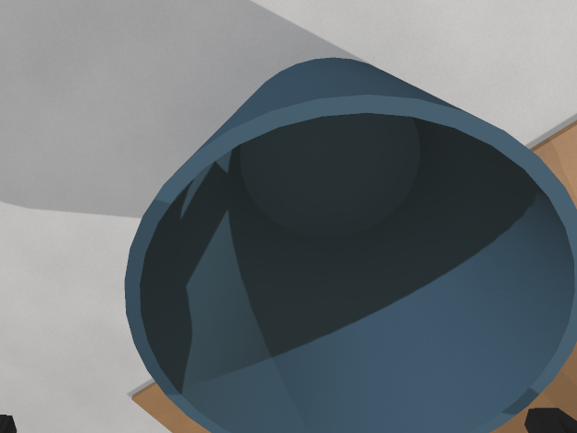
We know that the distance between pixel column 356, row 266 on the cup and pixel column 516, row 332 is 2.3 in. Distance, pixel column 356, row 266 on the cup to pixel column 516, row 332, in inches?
I get 2.3 in.

